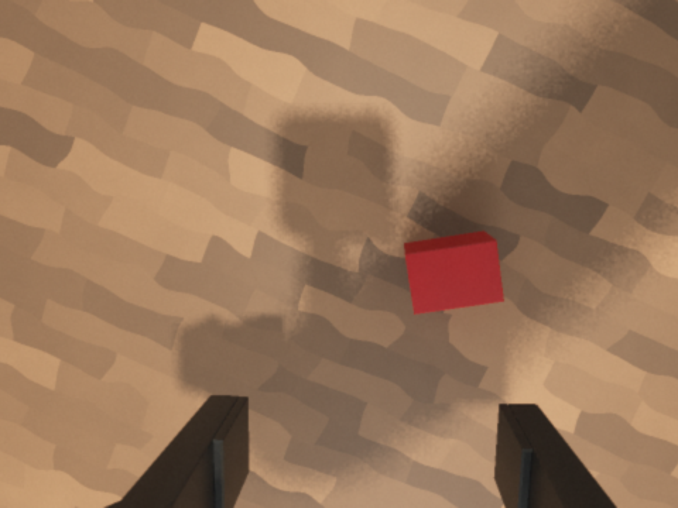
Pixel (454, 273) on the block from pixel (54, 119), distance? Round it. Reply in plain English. 19 cm
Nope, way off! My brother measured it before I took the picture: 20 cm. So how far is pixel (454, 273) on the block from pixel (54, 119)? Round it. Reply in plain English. Straight line: 20 cm.
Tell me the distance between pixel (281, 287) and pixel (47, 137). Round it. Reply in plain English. It comes to 13 cm.
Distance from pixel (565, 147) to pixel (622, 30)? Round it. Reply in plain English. It comes to 5 cm.
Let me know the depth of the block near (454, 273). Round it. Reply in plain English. The camera is 21 cm from the block near (454, 273).
